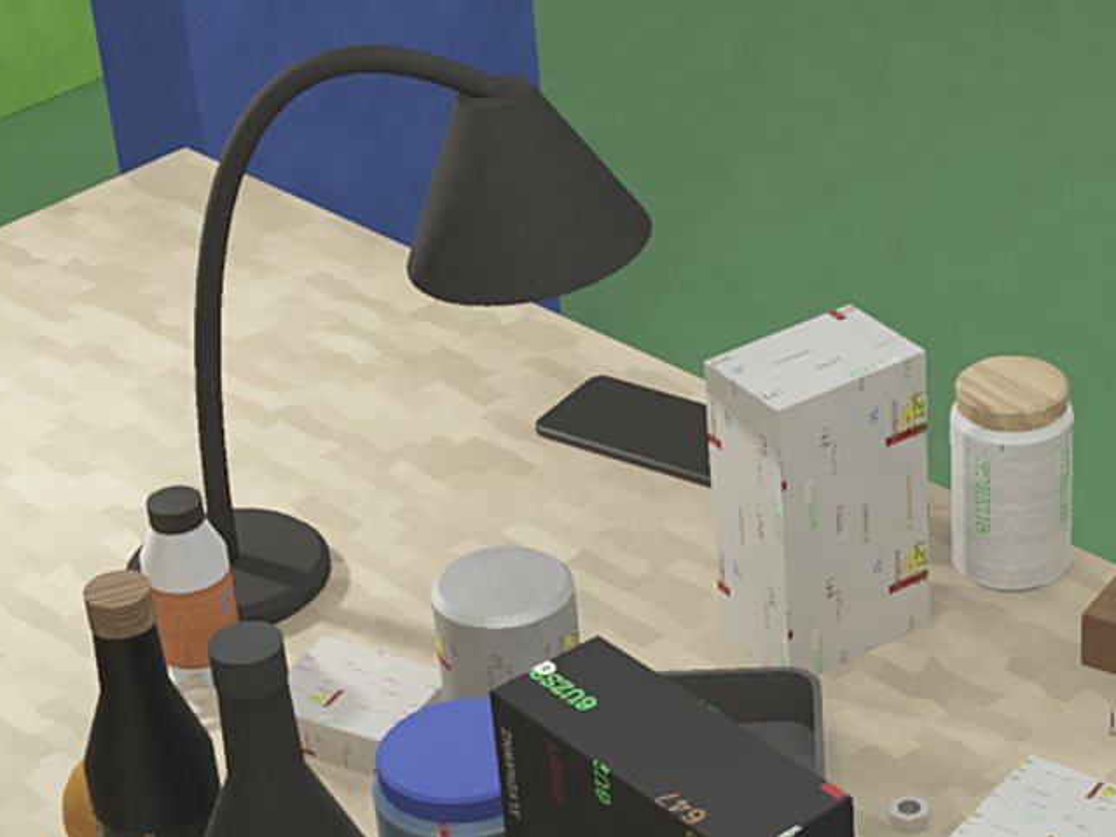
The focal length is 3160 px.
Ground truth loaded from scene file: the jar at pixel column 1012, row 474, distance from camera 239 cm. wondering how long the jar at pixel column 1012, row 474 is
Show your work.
Distance ≈ 239.0 cm (your figure)
Edges: (1012, 357), (1012, 591)
Apparent size = 591 - 357 = 234 px
Physical size = distance · apparent size / focal length = 239.0 · 234 / 3160 = 17.7 cm
